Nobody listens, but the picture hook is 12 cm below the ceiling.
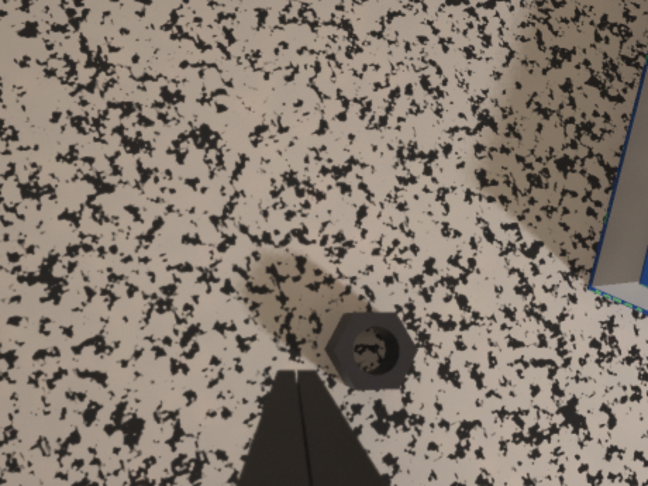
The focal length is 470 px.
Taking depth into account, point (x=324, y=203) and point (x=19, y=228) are 13 cm apart.
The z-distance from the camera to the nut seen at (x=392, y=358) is 20 cm.
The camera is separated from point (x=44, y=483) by 17 cm.
